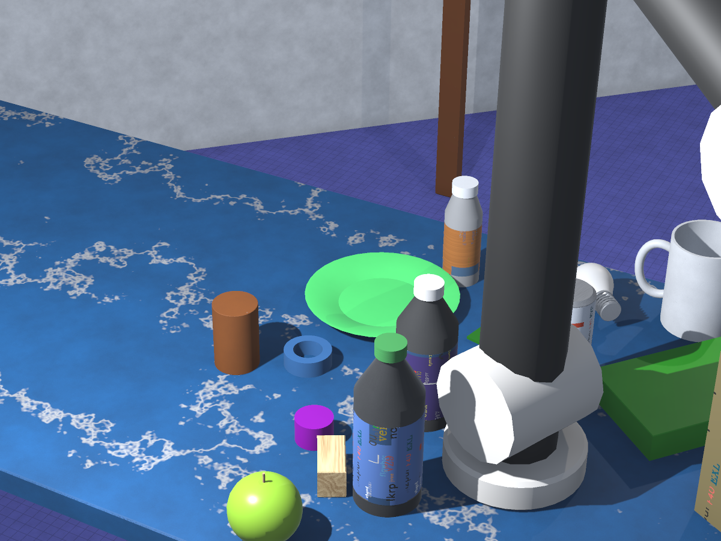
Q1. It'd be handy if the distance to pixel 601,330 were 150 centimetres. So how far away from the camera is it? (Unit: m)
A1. about 1.74 m

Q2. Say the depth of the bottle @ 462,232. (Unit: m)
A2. about 1.77 m

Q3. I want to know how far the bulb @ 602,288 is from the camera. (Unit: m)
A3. about 1.74 m

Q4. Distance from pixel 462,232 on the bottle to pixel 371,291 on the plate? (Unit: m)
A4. about 0.13 m

